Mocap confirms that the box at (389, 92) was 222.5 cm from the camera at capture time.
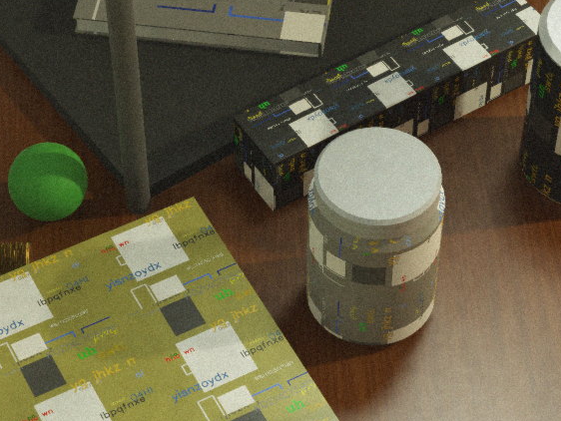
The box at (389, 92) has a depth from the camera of 222.5 cm.
